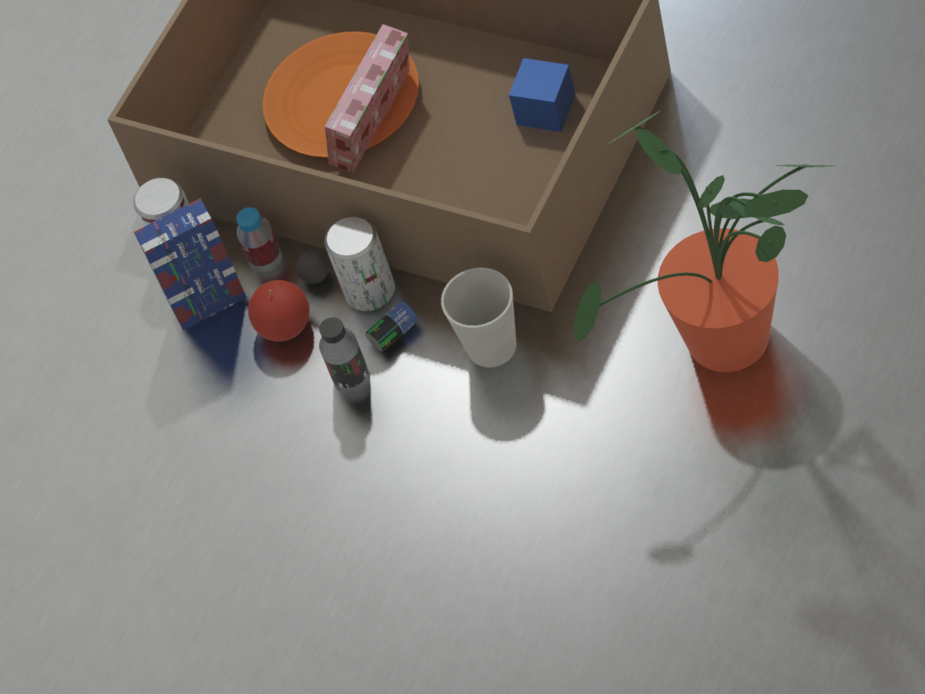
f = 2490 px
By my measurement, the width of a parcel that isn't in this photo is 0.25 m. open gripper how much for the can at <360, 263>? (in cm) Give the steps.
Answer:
Depth: about 309.2 cm
Edge pixels: (335, 273), (384, 254)
Size in the image = sqrt((384 - 335)^2 + (273 - 254)^2) = 53 px
Real size = depth * size in the image / focal length = 309.2 * 53 / 2490 = 6.6 cm
